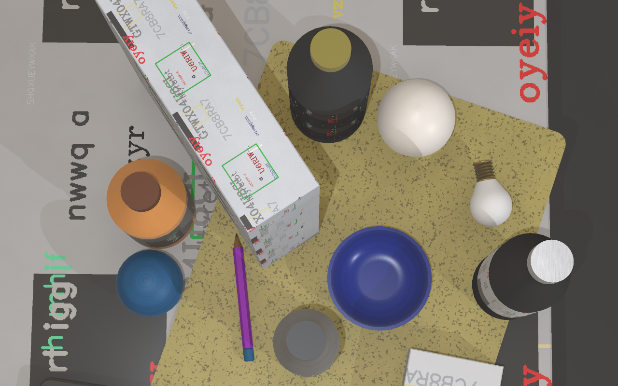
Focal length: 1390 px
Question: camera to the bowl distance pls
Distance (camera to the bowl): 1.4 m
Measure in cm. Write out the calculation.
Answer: Depth: about 140.0 cm (your figure)
There's nothing to calculate: the depth is 140.0 cm.
